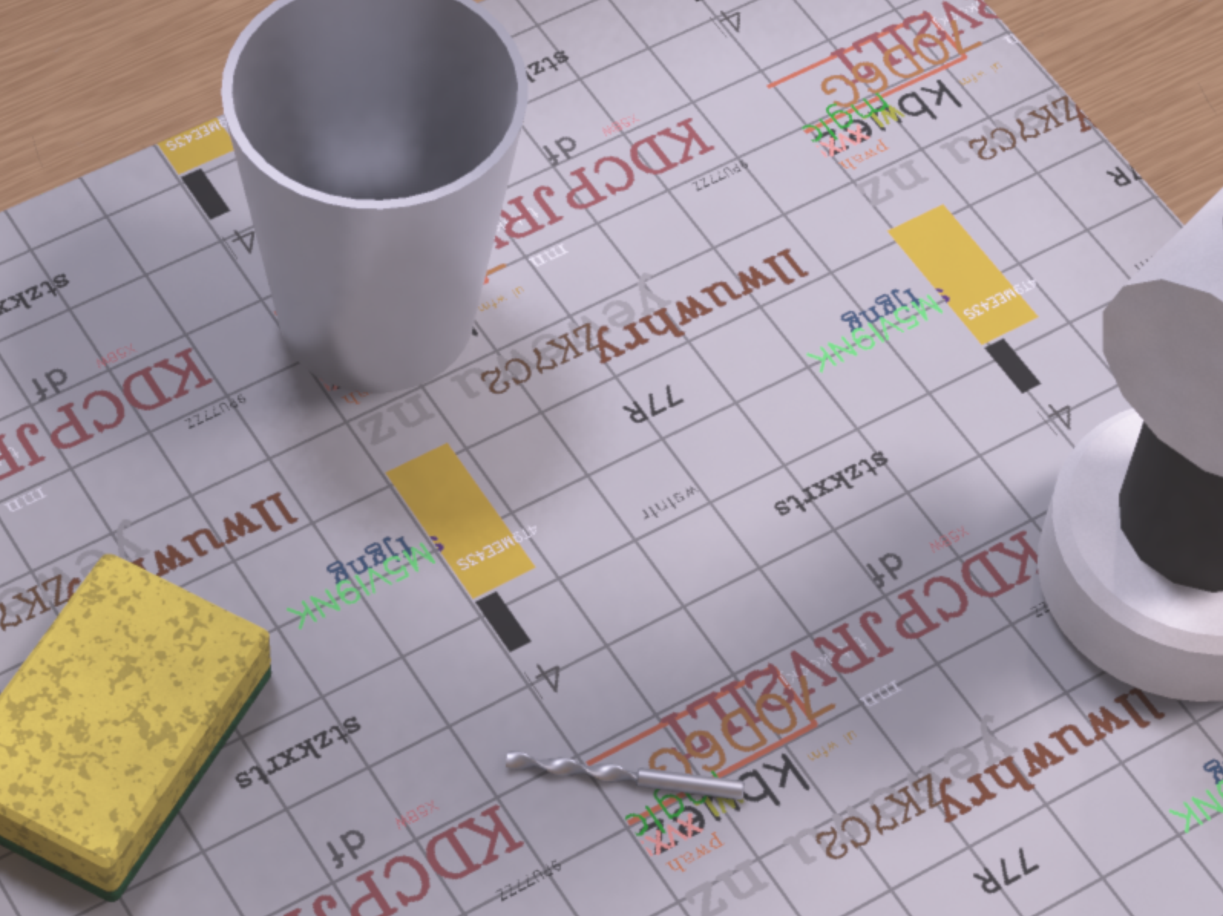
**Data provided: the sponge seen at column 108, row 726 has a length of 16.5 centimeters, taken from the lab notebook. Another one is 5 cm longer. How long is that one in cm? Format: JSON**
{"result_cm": 21.5}

